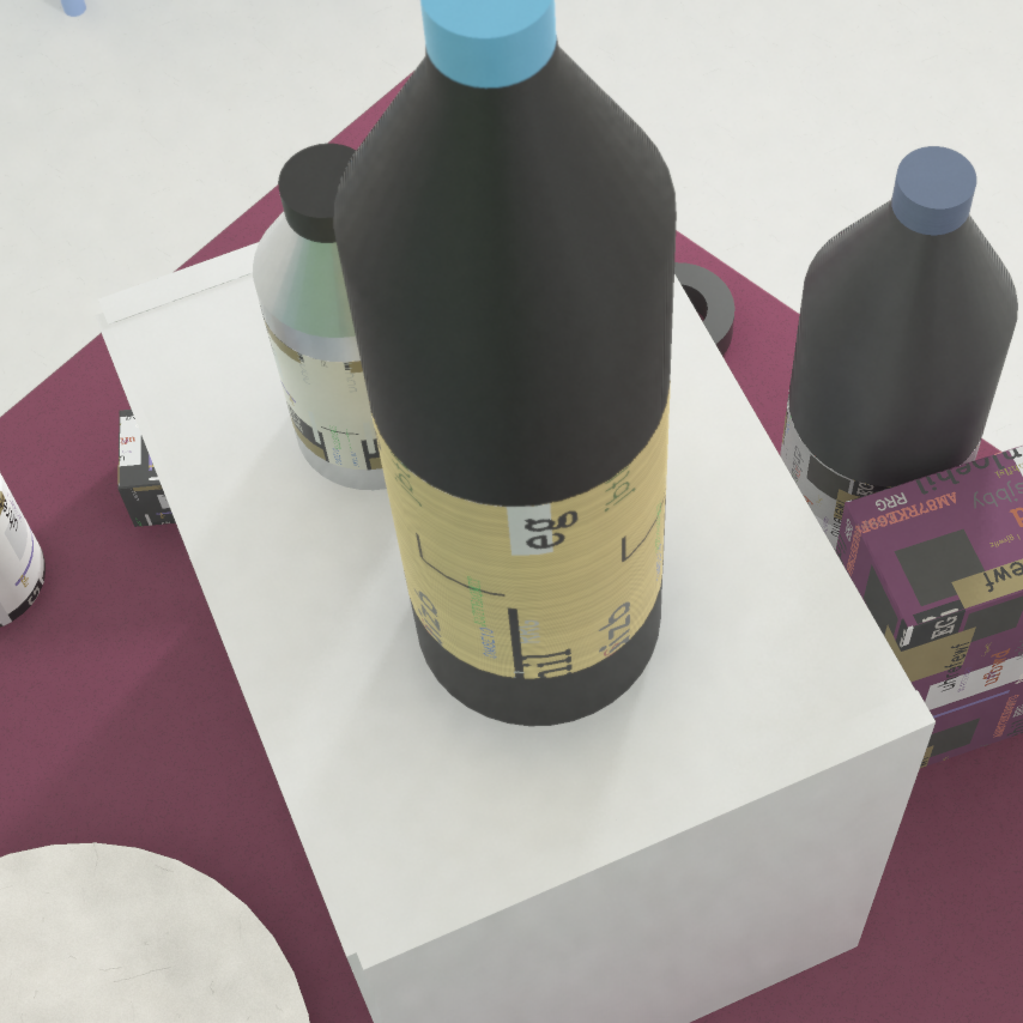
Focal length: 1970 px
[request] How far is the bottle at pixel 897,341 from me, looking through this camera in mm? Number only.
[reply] 775
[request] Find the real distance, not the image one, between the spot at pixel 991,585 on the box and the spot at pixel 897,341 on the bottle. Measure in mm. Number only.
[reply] 110
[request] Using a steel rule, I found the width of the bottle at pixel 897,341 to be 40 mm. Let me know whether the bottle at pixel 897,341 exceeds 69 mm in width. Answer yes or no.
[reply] no
